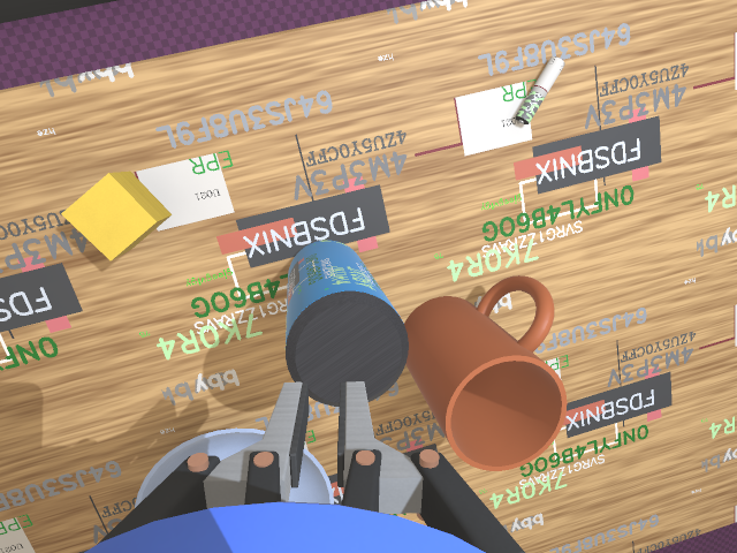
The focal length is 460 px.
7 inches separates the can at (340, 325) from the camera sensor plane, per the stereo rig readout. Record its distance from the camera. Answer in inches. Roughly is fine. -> No need to estimate: it's 7 inches.
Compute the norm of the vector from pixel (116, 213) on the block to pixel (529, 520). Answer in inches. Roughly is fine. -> I get 15 inches.
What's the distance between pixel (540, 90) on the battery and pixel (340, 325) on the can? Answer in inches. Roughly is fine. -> 8 inches
